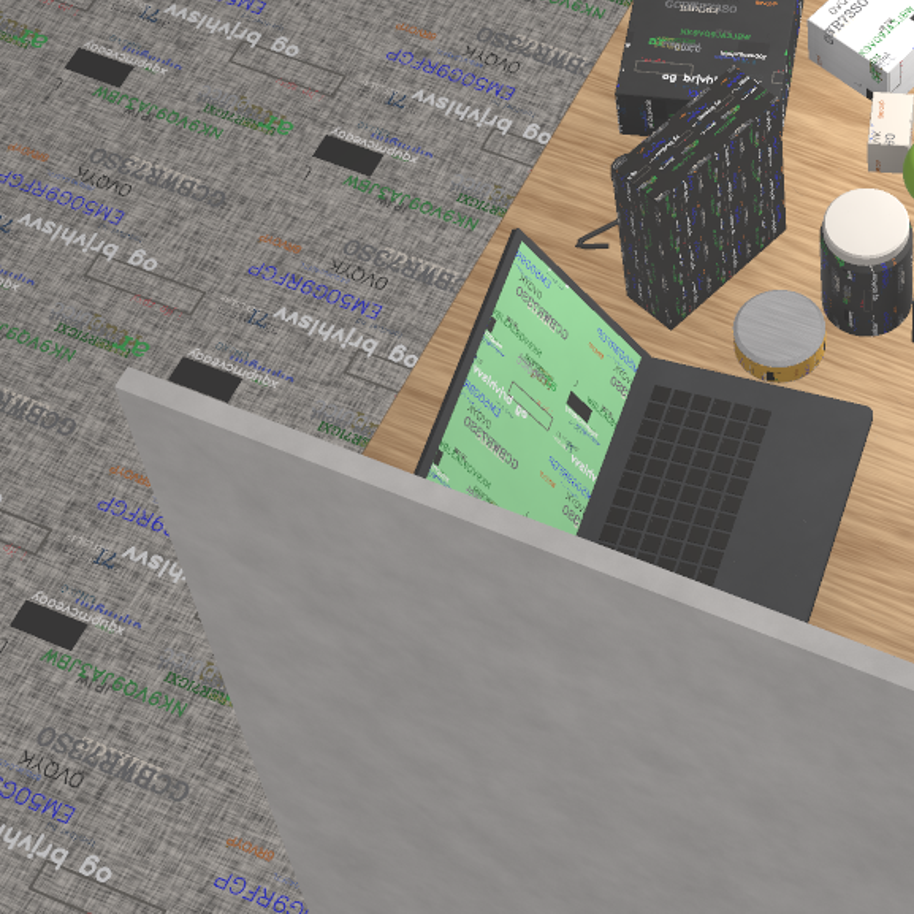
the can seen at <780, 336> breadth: 0.08 metres
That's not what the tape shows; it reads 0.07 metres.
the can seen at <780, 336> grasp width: 0.07 metres
